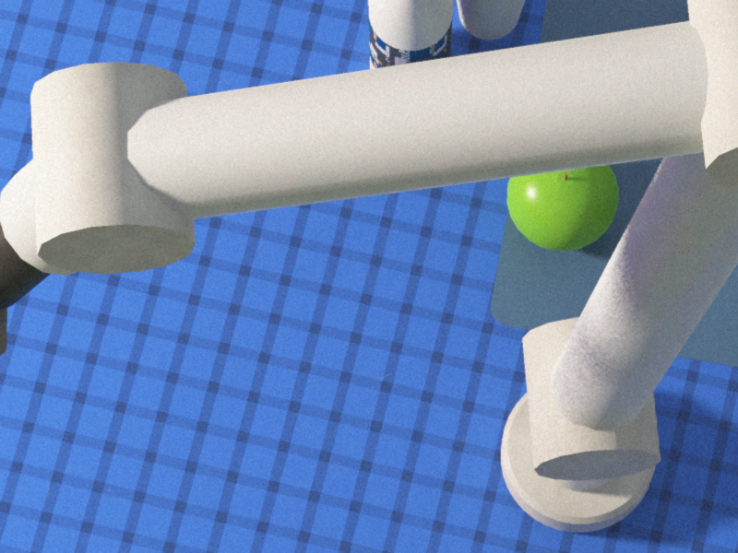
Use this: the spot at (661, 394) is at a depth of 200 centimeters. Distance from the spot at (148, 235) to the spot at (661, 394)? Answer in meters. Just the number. 0.63
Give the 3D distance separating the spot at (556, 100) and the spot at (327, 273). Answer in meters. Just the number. 0.69
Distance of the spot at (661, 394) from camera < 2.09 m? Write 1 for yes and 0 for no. 1
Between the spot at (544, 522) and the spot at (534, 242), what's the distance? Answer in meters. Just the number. 0.18
